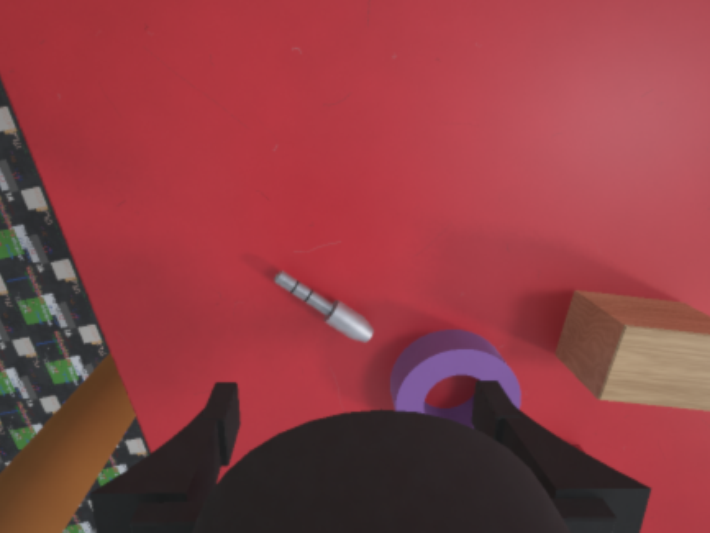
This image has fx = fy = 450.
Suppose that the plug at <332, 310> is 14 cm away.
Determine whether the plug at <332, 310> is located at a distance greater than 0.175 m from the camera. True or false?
False.
